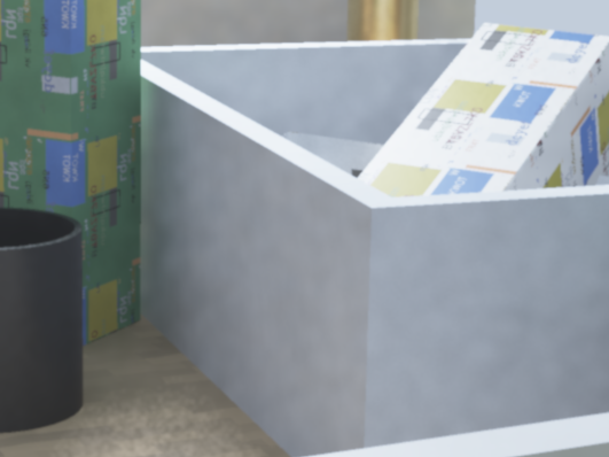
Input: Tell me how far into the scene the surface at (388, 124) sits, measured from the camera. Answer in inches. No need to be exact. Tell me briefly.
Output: Close to 44 in.
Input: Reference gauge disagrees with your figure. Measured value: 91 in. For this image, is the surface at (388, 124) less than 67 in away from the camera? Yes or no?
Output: No.
